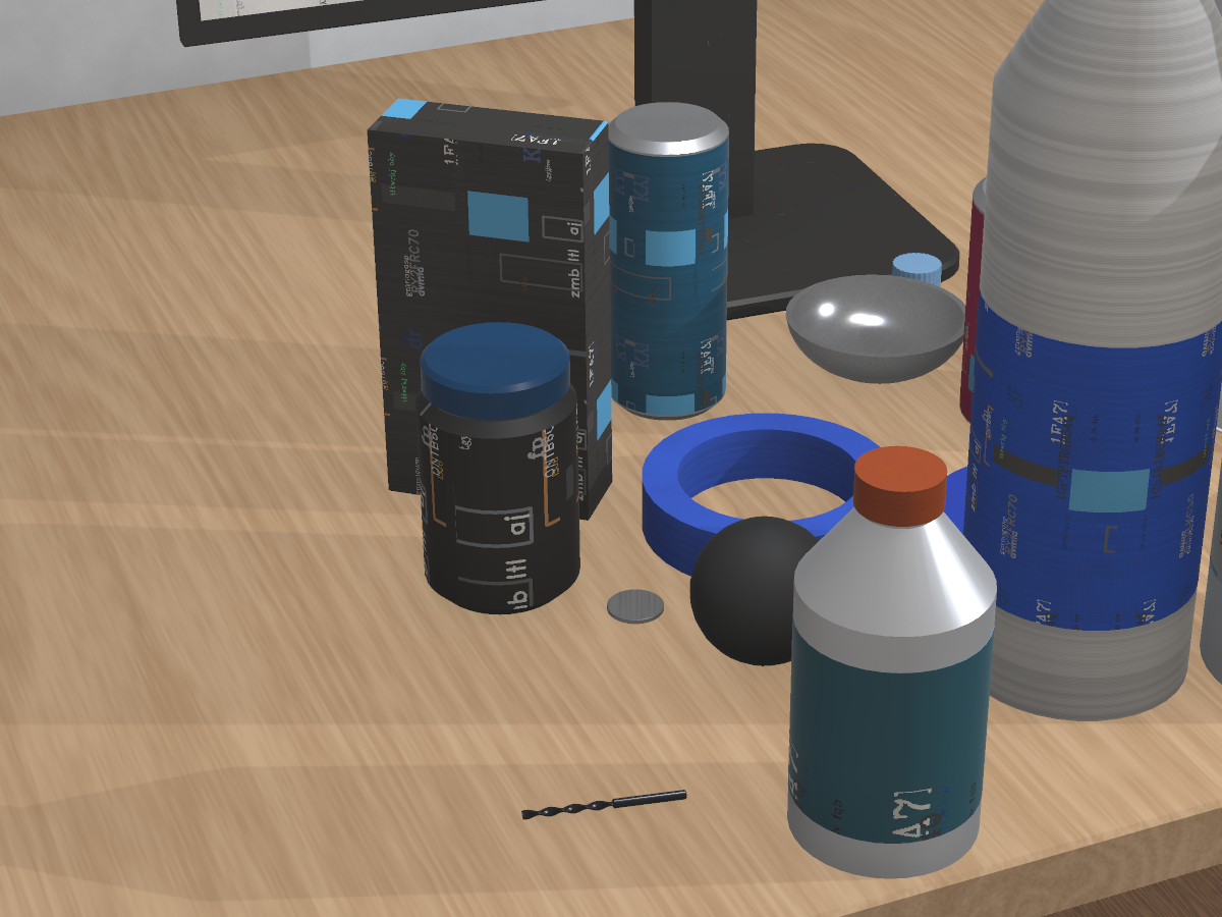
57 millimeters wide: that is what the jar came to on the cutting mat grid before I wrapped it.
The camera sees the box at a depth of 982 millimeters.
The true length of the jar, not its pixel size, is 106 millimeters.
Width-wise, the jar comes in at 57 millimeters.
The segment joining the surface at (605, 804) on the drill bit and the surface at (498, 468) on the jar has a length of 135 millimeters.
